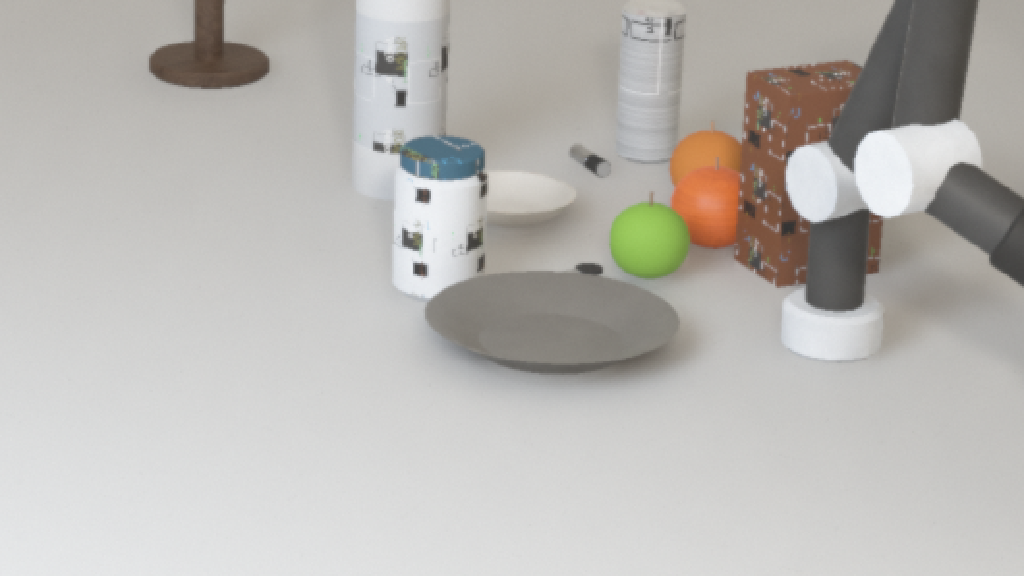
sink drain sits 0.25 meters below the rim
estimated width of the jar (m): 0.07
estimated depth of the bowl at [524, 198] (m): 2.67
